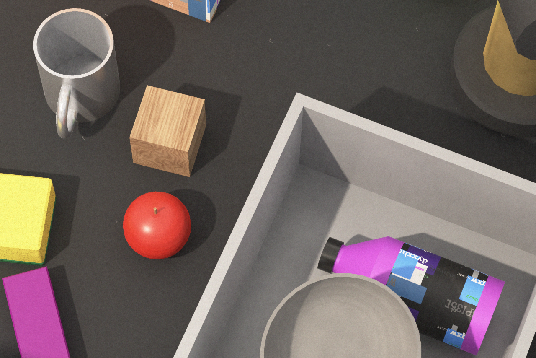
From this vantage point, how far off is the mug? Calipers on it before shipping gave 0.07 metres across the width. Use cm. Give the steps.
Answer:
Actual span = 7.0 cm, as given
Endpoints: (41, 79), (116, 61)
Span in pixels = sqrt((116 - 41)^2 + (79 - 61)^2) = 77 px
Focal length: about 1630 px
Distance = focal length * actual span / span in pixels = 1630 * 7.0 / 77 = 148.2 cm
